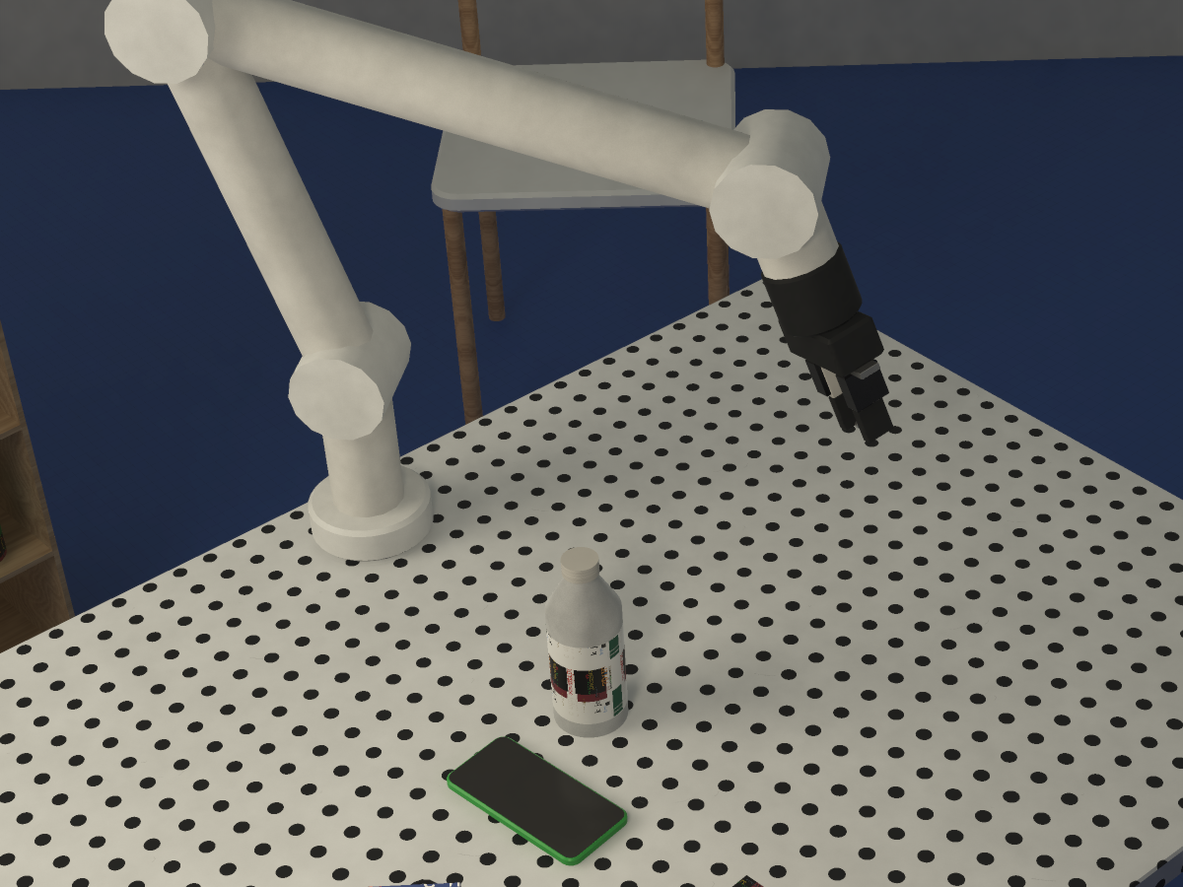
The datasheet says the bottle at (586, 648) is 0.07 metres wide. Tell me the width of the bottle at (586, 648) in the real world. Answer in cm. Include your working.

Physical size: about 7.0 cm (as stated)
So the width is 7.0 cm.
